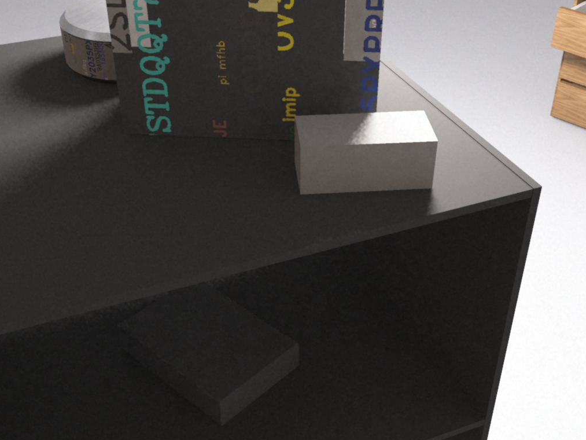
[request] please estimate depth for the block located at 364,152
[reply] I'd estimate 0.406m.
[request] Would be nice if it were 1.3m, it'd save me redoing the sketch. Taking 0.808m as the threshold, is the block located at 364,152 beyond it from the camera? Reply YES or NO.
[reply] NO.
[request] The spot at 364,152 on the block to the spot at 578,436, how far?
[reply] Roughly 0.708m.
